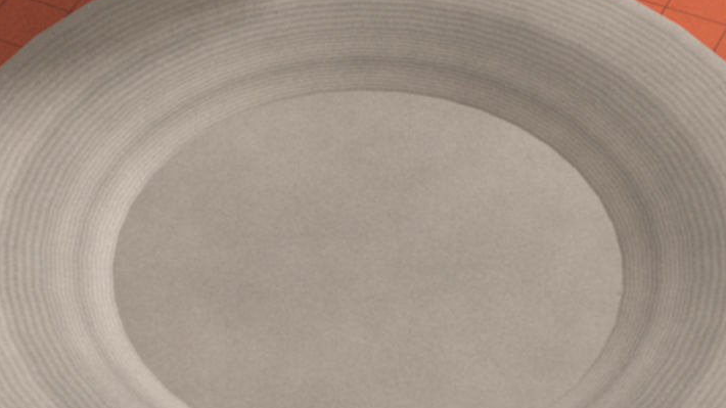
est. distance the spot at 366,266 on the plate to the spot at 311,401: 3.8 cm
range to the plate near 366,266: 50.6 cm
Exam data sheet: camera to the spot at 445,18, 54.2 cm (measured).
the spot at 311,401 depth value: 47.3 cm
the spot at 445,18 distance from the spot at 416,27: 0.7 cm
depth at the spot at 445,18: 54.2 cm
